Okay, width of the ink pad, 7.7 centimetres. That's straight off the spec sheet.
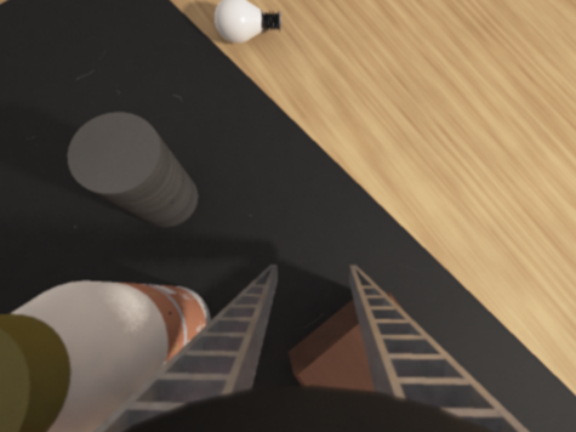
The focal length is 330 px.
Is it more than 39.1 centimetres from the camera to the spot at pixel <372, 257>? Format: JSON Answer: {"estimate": false}
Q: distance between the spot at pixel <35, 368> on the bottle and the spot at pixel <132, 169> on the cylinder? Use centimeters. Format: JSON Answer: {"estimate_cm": 9}
